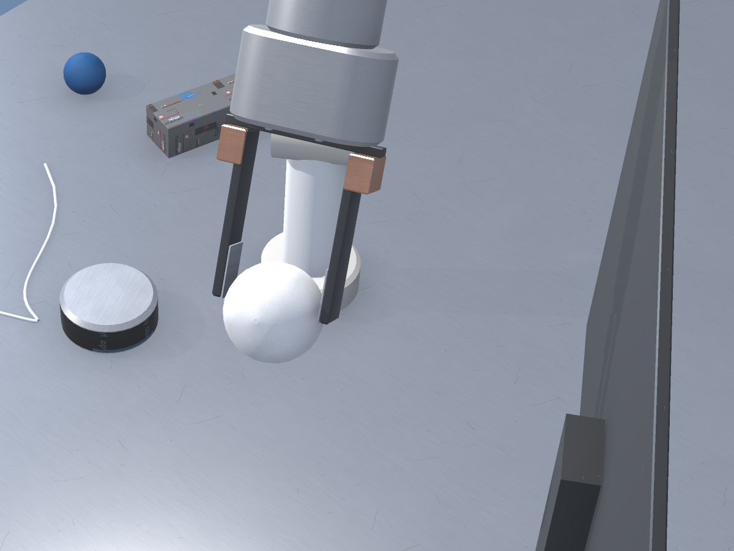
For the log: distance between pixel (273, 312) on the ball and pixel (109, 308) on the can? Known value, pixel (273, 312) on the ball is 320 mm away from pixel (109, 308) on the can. 320 mm
